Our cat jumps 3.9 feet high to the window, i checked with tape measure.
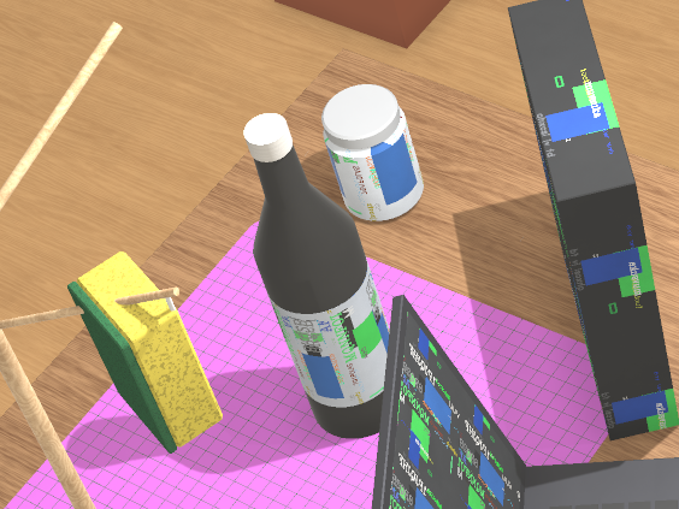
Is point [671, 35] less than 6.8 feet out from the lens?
No.
